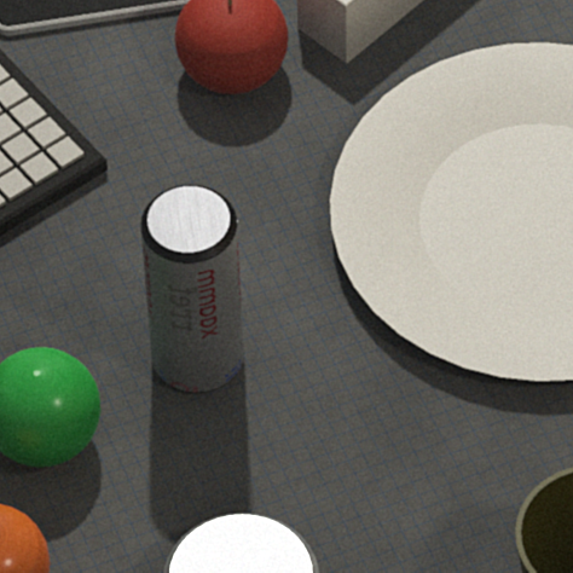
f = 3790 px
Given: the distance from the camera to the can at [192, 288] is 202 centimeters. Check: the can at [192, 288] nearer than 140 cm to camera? nope
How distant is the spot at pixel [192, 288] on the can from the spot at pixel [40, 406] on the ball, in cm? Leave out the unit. 10
